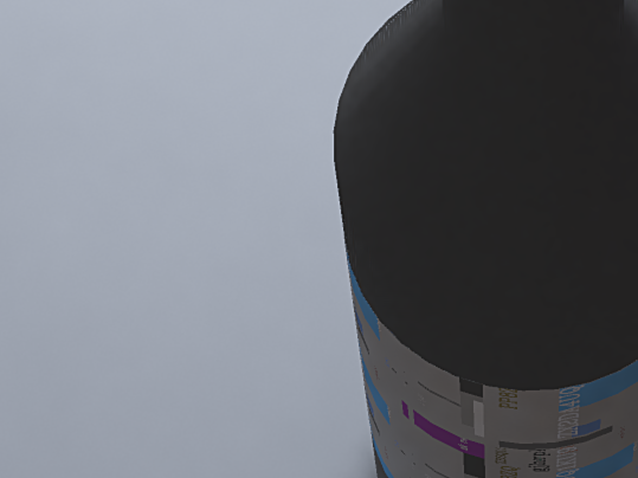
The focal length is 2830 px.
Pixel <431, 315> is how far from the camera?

Around 53.6 cm

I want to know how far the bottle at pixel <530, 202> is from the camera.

Around 50.4 cm

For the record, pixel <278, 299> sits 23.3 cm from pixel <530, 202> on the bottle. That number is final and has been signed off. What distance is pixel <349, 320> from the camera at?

Around 72.7 cm

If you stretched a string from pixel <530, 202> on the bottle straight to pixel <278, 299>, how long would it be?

23.3 cm

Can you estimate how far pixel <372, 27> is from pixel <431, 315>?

Around 23.6 cm

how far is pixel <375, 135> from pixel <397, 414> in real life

Around 10.5 cm

